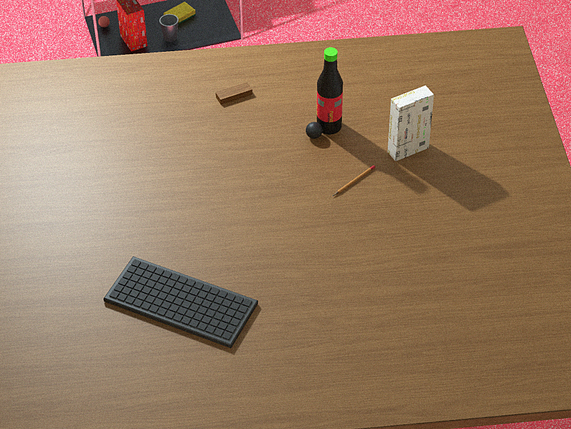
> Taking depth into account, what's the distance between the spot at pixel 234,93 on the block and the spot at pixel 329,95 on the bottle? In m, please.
0.28 m.
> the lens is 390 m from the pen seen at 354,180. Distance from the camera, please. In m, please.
390 m can't be right. It looks like about 3.16 m.
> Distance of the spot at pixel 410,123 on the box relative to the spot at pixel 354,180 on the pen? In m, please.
0.18 m.
